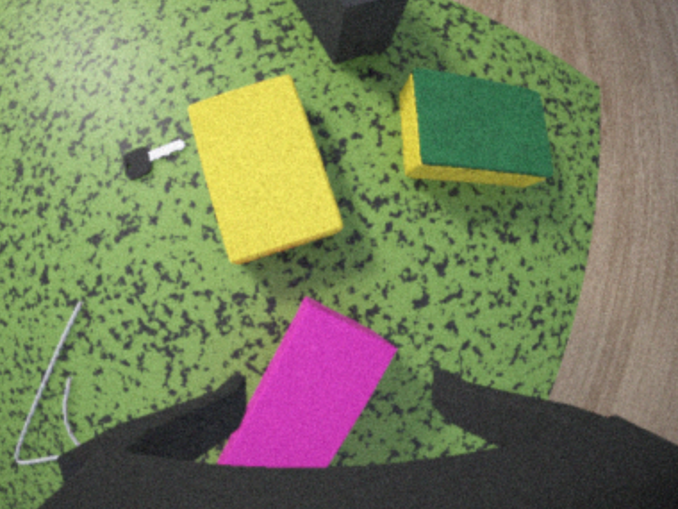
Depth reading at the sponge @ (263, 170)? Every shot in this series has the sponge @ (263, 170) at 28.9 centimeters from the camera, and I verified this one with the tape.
28.9 centimeters

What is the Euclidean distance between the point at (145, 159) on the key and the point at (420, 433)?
39.7 centimeters

